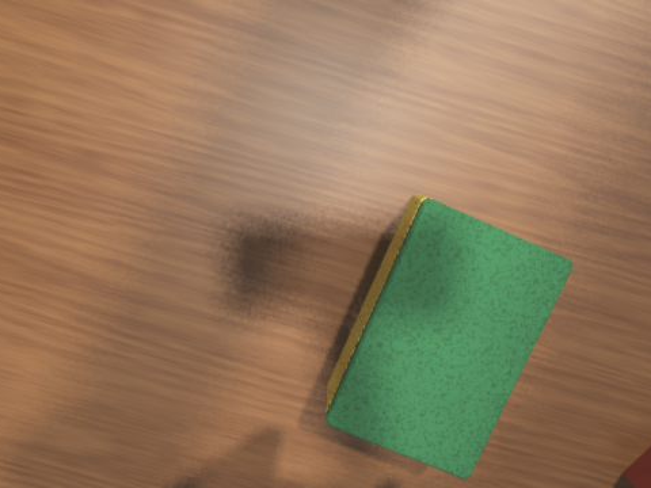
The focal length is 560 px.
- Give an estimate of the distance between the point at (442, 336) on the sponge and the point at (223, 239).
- 9.7 centimeters
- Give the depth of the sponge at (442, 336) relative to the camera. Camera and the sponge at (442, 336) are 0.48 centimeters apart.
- That 0.48 centimeters doesn't fit this picture. I'd estimate 19.7 centimeters.
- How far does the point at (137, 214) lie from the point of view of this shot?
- 23 centimeters
